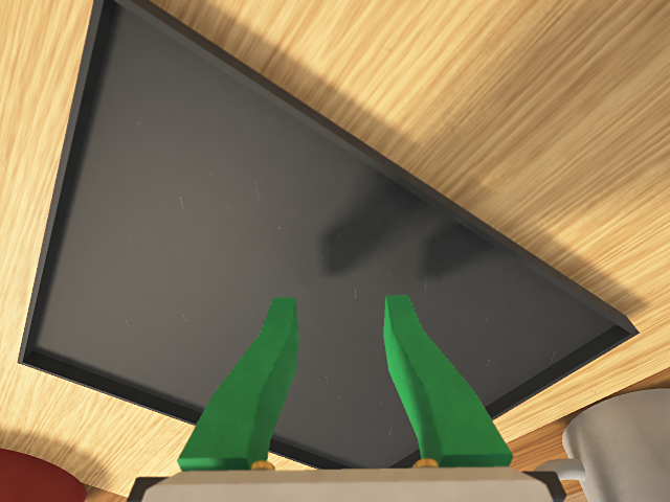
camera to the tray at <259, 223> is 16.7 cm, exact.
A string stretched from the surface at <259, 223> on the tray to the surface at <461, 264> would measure 9.4 cm.
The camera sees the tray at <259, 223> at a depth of 16.7 cm.
